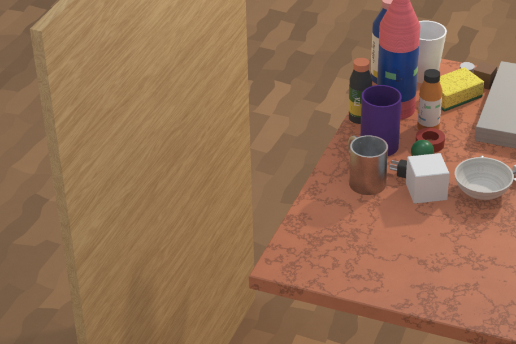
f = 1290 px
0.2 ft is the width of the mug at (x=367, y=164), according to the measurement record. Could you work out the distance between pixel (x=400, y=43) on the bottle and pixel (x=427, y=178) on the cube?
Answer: 0.9 ft
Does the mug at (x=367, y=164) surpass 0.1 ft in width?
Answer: Yes
